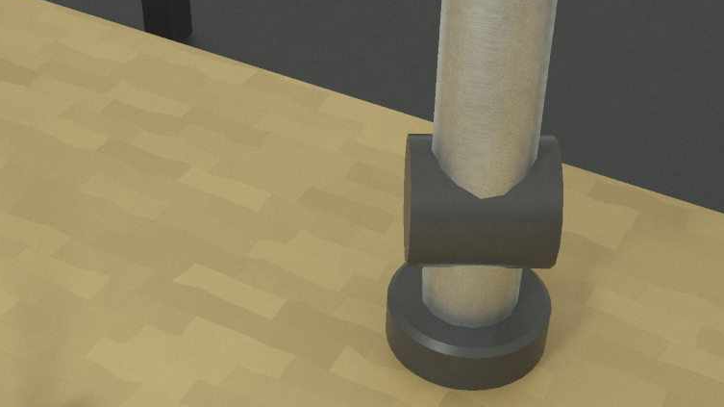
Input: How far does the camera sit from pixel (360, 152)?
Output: The z-distance from the camera to pixel (360, 152) is 90.7 cm.
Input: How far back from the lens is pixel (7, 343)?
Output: The distance between the lens and pixel (7, 343) is 75.2 cm.
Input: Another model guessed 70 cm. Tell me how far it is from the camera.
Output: Seen from the camera, pixel (7, 343) lies at a depth of 75.2 cm.
